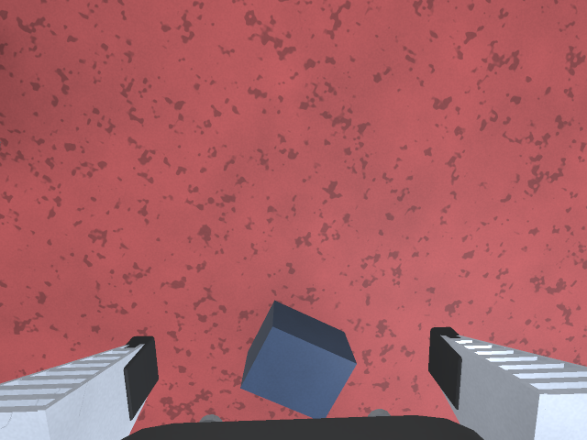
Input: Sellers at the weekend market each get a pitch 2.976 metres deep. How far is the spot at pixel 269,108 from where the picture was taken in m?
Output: 0.113 metres
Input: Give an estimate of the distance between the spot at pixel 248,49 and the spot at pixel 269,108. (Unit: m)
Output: 0.024 metres
